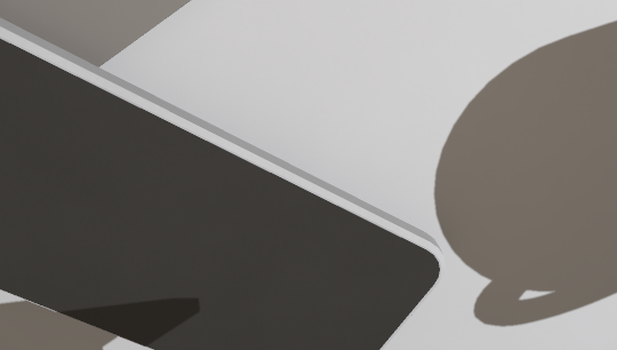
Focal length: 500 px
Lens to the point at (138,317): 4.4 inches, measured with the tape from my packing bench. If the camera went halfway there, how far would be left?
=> 2.2 inches
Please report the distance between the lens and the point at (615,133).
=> around 4.1 inches
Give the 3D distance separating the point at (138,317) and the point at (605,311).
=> around 4.4 inches
